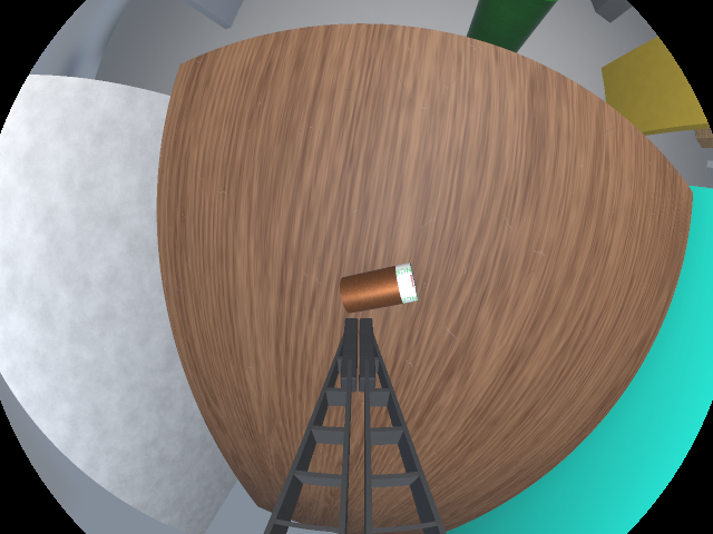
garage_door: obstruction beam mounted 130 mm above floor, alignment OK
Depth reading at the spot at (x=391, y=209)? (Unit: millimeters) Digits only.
197

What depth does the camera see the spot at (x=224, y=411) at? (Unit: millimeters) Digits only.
358

